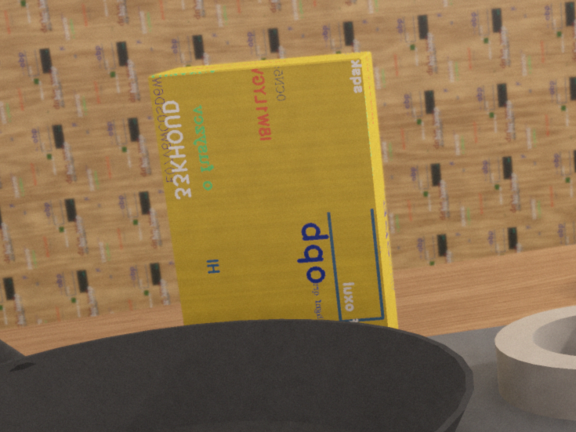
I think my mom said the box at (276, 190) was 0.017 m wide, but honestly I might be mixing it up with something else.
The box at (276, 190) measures 0.106 m across.
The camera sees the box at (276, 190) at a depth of 0.582 m.
